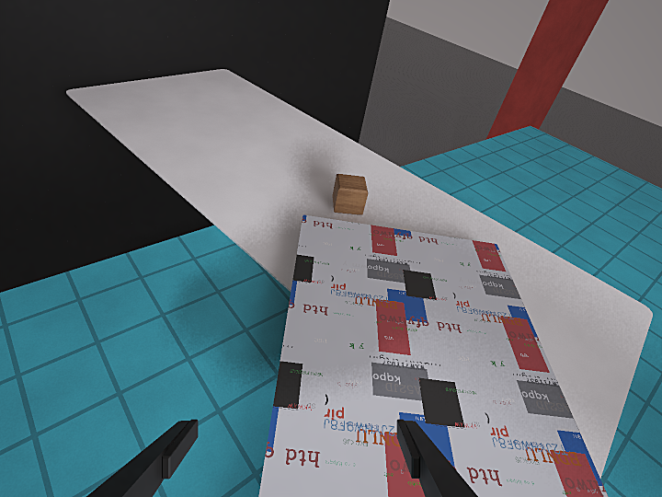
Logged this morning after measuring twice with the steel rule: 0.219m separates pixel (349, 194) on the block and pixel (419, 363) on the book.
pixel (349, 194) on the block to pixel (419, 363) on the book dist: 0.219m
